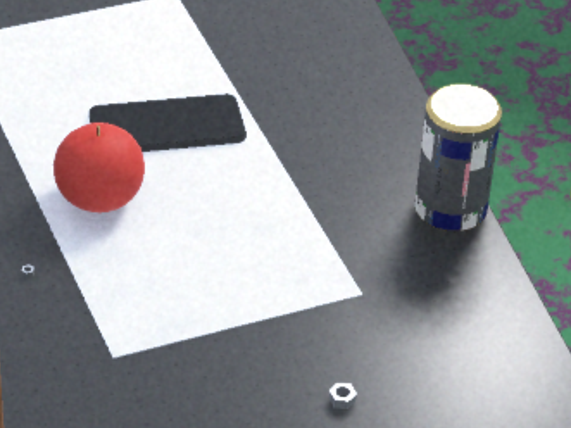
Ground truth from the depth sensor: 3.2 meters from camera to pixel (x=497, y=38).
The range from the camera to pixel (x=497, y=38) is 3.2 meters.
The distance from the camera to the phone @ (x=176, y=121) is 1.98 meters.
